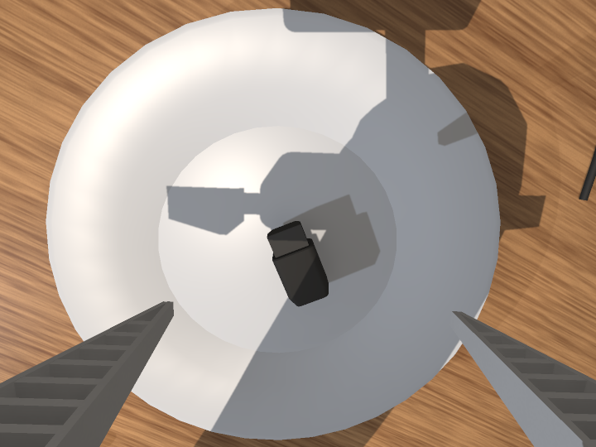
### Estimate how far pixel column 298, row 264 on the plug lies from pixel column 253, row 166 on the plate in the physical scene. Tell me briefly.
They're about 5.6 cm apart.

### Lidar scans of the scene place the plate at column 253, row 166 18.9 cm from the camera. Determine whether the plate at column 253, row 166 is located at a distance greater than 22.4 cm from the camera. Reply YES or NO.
NO

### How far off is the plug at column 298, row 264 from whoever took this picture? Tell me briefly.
That's 18.6 cm.

